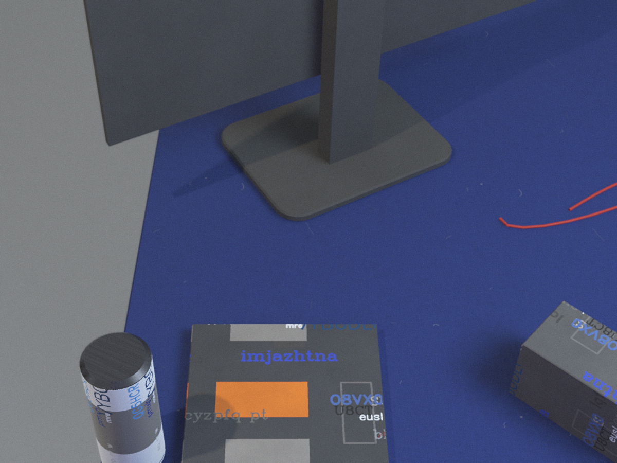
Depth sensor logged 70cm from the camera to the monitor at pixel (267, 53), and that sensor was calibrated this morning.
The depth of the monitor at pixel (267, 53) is 70cm.
